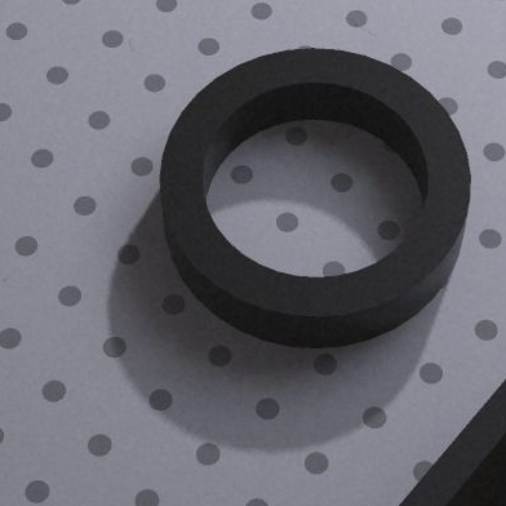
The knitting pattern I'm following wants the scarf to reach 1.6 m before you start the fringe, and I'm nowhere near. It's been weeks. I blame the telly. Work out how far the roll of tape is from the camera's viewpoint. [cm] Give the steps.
Physical span ≈ 10.3 cm
Edges: (161, 198), (469, 198)
Apparent span = 469 - 161 = 308 px
Focal length ≈ 1870 px
Distance from the camera = focal length * physical span / apparent span = 1870 * 10.3 / 308 = 62.5 cm
